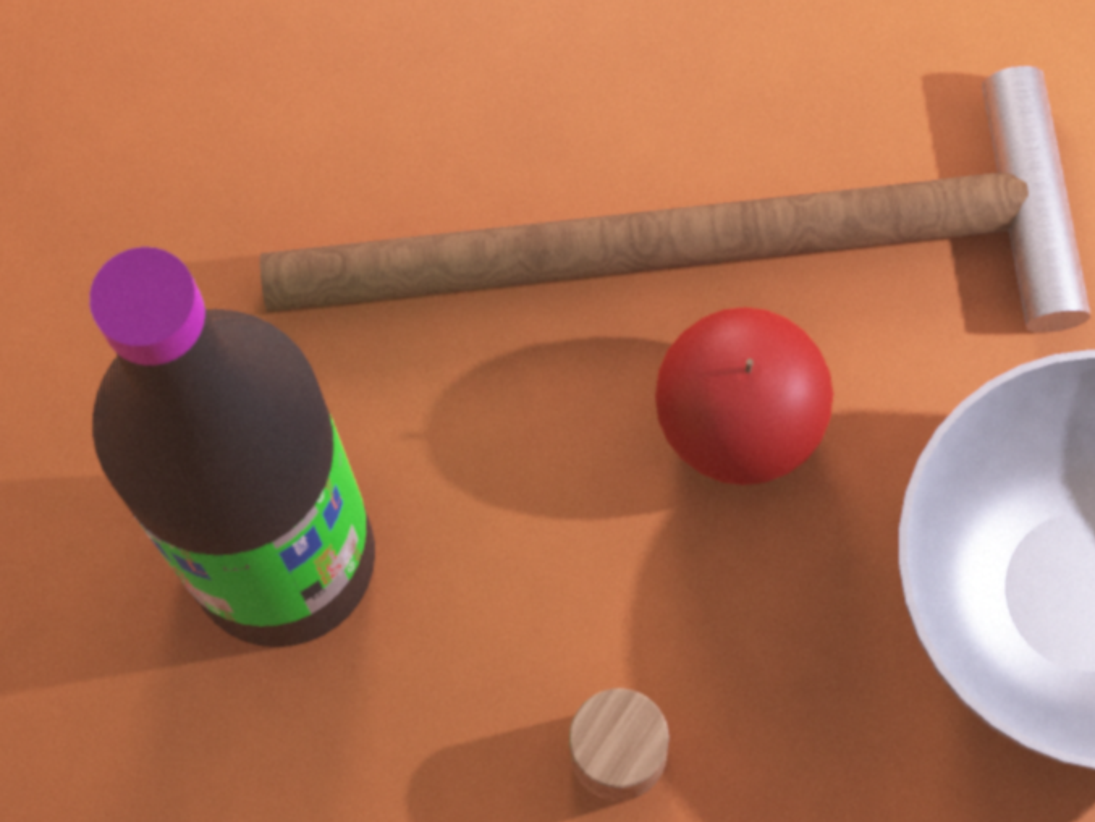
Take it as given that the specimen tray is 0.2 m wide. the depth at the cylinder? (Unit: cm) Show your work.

Real span ≈ 3.7 cm
Edges: (570, 744), (667, 744)
Span in the image = 667 - 570 = 97 px
Focal length ≈ 2380 px
Distance from the camera = focal length · real span / span in the image = 2380 · 3.7 / 97 = 90.8 cm
